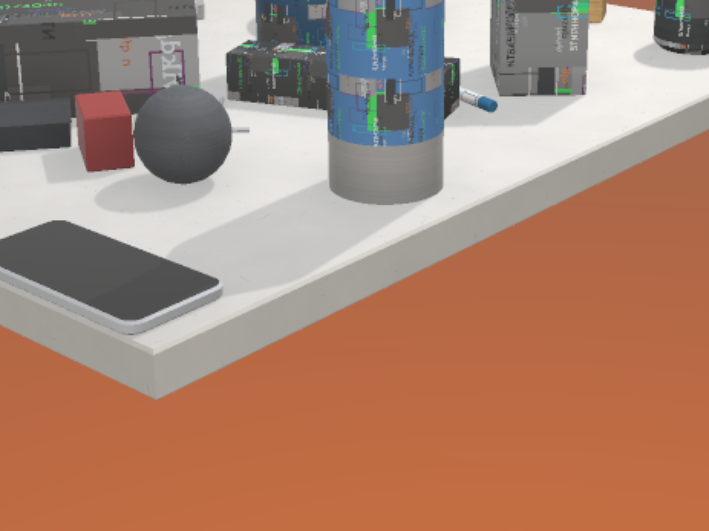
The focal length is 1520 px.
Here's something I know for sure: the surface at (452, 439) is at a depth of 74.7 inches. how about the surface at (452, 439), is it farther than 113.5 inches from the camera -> No
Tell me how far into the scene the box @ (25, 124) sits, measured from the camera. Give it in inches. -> 31.4 inches
